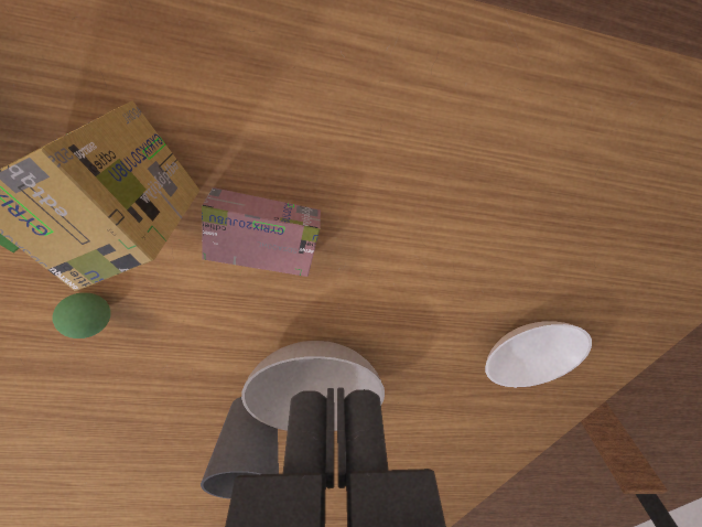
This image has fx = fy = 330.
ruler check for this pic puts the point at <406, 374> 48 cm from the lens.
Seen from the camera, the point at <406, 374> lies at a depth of 48 cm.
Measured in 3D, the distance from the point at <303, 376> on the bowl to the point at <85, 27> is 40.8 cm.
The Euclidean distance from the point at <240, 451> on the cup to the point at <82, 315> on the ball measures 24.2 cm.
